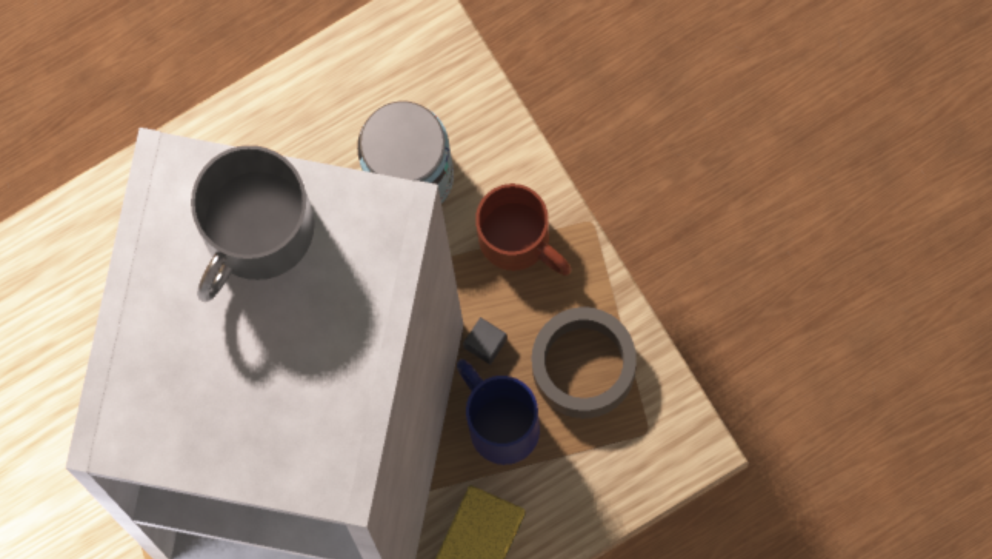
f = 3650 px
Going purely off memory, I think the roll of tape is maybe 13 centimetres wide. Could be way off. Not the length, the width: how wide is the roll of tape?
10 centimetres.
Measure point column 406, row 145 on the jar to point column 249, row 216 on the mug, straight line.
51 centimetres.
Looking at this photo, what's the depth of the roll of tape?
350 centimetres.
